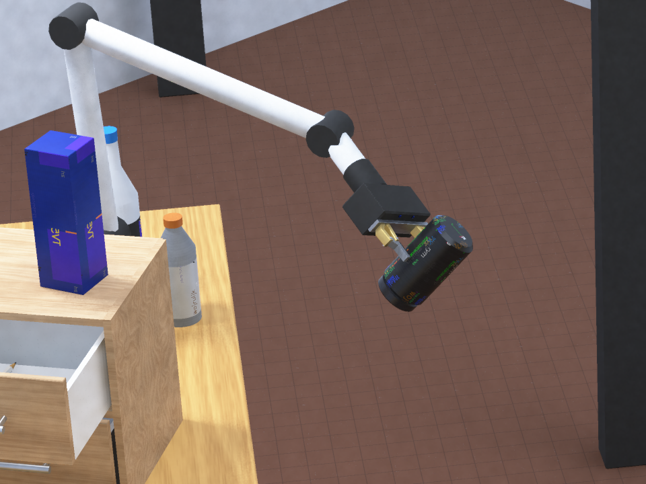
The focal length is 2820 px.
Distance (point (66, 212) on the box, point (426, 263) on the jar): 0.54 m
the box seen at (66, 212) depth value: 3.87 m
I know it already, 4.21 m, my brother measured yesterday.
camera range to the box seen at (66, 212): 4.21 m
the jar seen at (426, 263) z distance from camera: 4.42 m
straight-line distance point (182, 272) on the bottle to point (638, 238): 1.44 m
